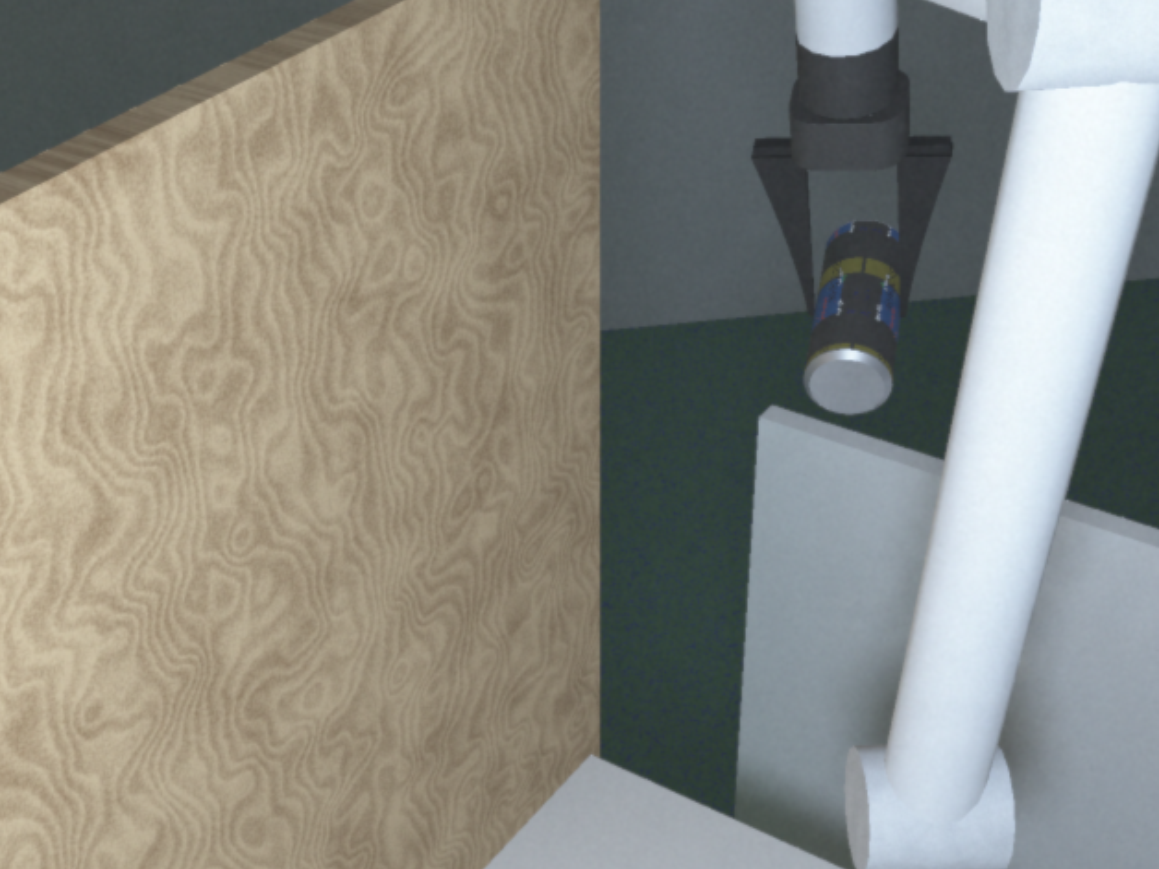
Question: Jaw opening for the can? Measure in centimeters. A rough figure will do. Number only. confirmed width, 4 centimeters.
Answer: 4

